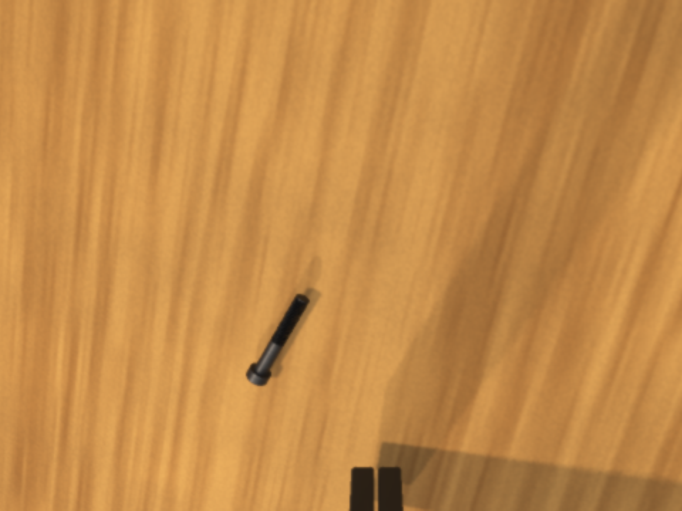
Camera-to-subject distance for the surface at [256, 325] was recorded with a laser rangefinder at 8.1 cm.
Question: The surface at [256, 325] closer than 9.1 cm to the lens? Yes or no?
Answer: Yes

